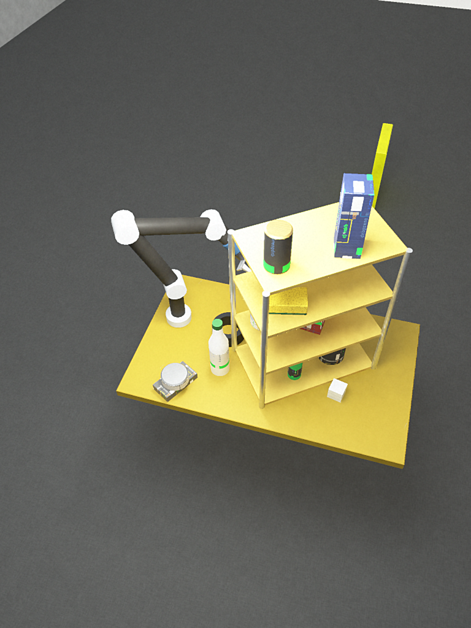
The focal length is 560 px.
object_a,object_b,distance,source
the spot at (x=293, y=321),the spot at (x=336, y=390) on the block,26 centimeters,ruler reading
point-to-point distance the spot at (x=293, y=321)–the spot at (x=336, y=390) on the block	26 centimeters
